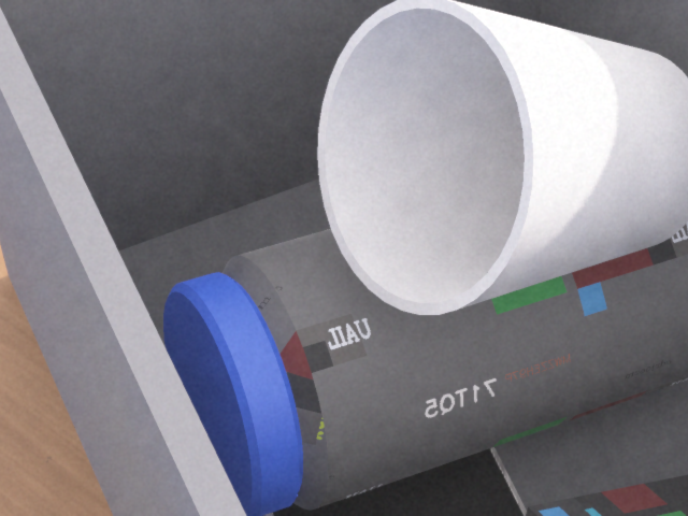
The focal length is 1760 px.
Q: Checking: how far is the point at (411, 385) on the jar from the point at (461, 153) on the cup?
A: Between the point at (411, 385) on the jar and the point at (461, 153) on the cup, the distance is 6.5 cm.
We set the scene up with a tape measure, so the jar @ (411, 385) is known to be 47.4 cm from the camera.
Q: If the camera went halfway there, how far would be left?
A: That comes to 23.7 cm.
